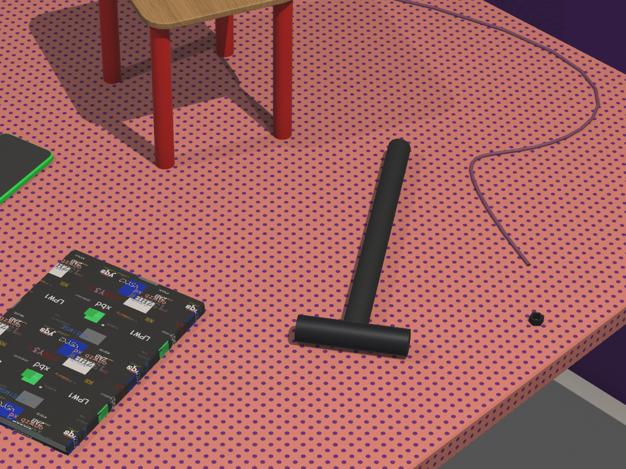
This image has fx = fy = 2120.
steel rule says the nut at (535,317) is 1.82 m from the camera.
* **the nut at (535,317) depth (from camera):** 1.82 m
